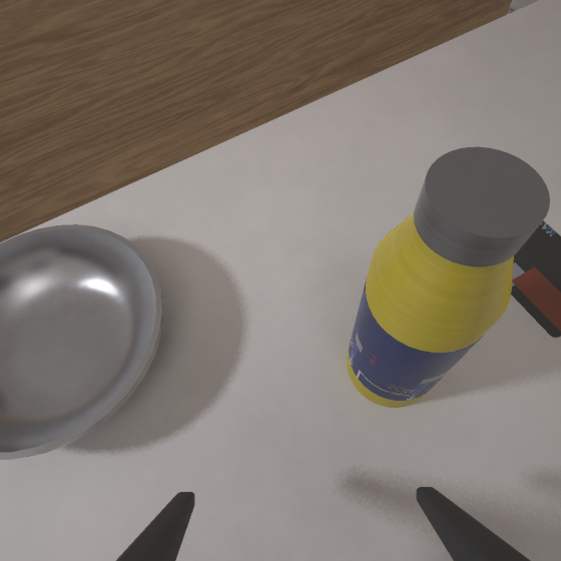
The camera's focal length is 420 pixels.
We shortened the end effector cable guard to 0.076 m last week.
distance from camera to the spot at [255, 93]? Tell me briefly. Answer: Somewhere near 0.549 m.
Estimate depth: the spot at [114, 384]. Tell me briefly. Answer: 0.22 m, roughly.
